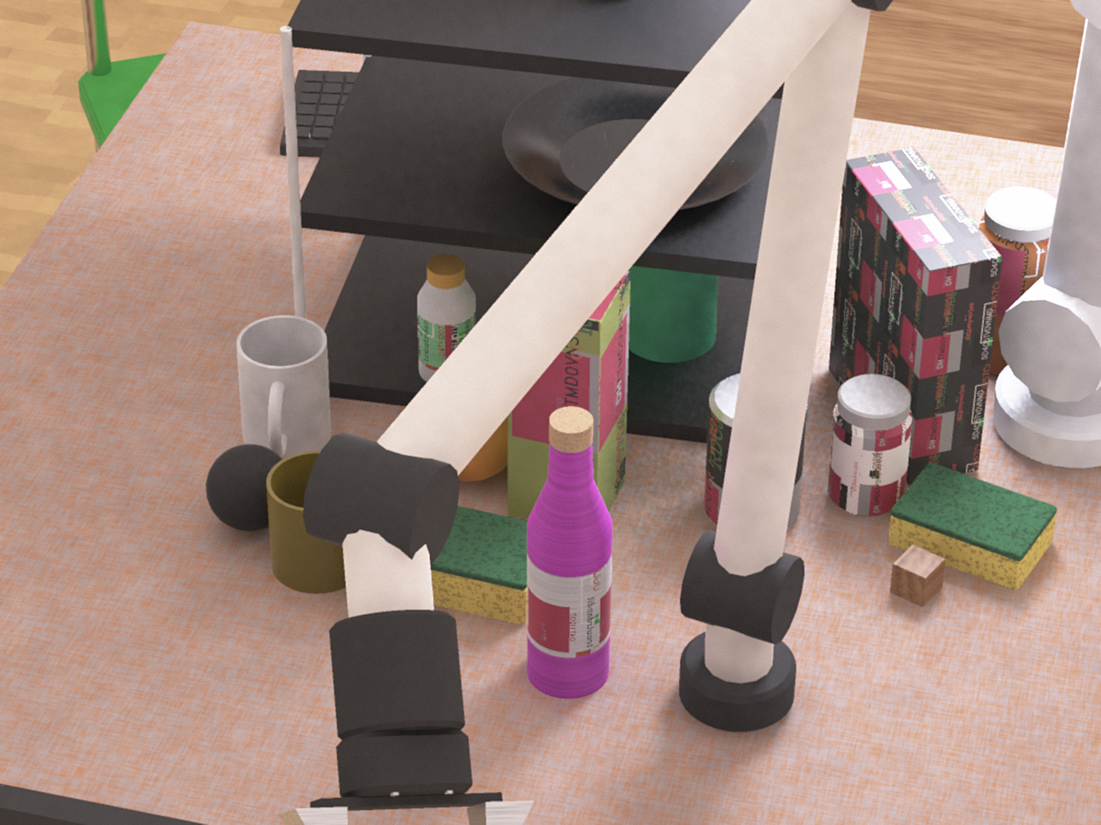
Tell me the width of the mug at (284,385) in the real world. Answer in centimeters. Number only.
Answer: 7
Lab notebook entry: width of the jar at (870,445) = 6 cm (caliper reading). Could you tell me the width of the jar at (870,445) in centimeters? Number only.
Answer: 6
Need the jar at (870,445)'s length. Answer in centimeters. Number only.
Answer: 11
